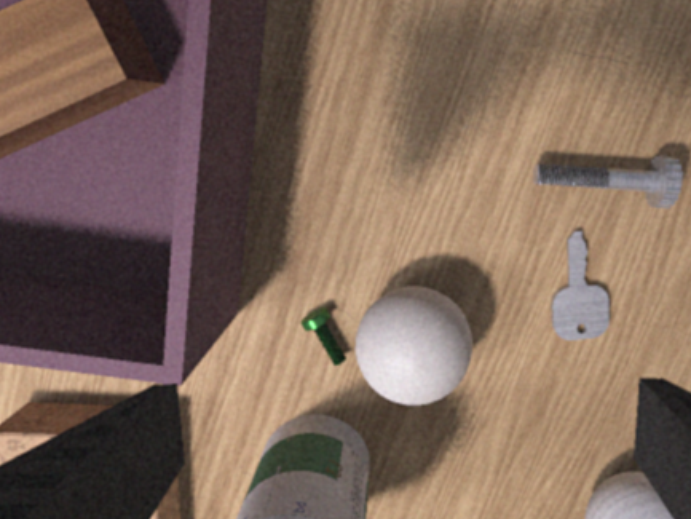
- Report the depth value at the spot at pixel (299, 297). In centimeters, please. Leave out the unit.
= 24
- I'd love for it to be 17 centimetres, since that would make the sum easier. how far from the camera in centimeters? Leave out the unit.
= 24
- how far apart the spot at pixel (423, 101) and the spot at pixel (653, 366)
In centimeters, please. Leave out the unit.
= 14.3
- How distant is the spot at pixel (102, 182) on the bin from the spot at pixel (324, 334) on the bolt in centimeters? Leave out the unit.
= 10
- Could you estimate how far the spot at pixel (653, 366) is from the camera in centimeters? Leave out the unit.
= 23.5
